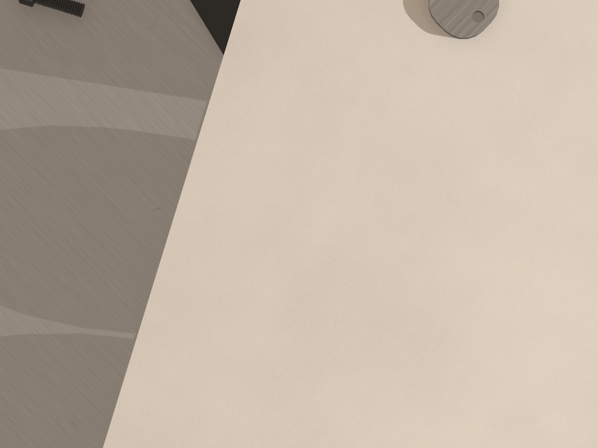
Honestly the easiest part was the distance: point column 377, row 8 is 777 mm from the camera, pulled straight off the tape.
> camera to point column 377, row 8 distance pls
777 mm
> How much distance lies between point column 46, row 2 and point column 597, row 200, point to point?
273 mm
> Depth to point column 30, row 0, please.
939 mm
